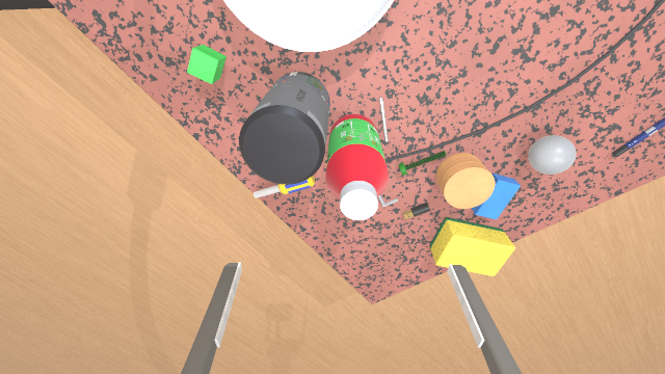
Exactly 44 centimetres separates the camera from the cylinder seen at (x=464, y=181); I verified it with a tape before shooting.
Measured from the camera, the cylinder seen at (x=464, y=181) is 44 centimetres away.
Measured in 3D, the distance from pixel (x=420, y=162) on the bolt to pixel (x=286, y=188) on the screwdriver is 21.3 centimetres.
